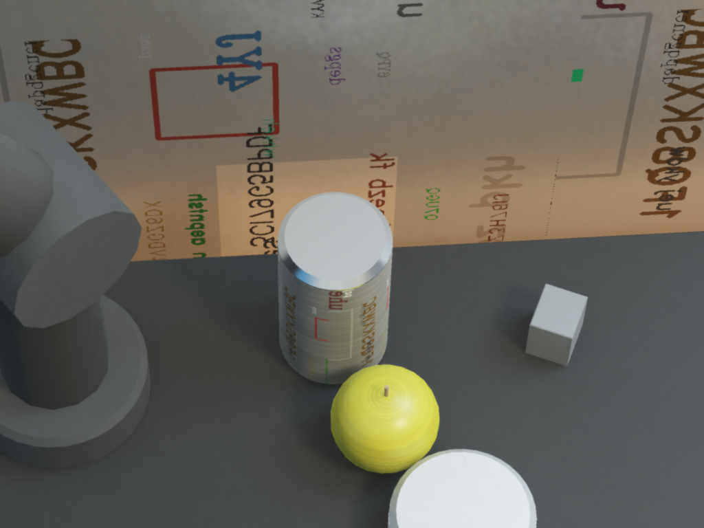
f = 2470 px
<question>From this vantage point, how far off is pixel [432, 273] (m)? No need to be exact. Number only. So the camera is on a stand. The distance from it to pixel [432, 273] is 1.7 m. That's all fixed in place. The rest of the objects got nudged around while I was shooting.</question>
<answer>1.7</answer>
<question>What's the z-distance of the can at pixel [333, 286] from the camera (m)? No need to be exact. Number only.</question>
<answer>1.5</answer>
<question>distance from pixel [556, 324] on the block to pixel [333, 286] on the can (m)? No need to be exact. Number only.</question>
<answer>0.2</answer>
